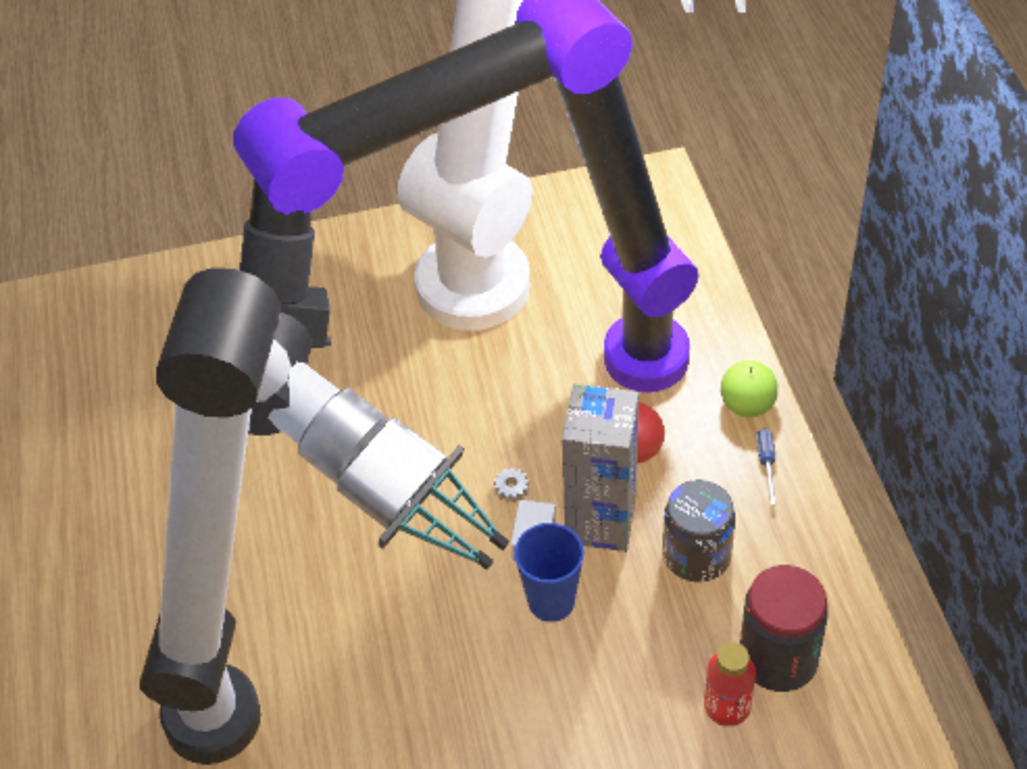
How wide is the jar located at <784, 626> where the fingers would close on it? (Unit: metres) 0.08 m
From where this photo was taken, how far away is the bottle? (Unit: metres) 1.63 m
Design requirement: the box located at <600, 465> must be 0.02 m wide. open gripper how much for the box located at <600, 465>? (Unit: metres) 0.08 m
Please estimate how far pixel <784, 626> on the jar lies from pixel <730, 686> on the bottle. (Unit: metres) 0.08 m
